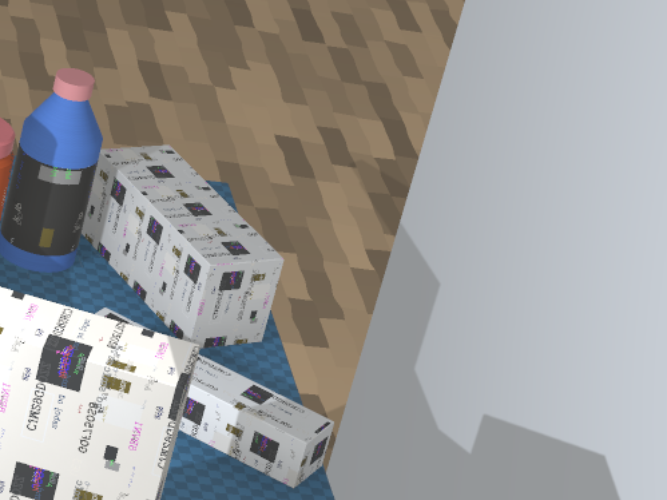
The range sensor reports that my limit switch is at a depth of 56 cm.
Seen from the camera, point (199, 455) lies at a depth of 212 cm.
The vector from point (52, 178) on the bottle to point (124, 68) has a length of 256 cm.
